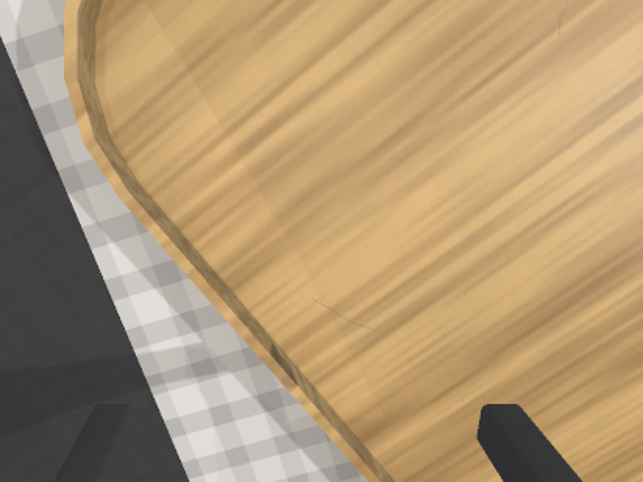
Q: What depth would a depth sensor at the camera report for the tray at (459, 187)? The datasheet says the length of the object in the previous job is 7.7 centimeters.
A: approximately 16 centimeters
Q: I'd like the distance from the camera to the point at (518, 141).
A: approximately 16 centimeters
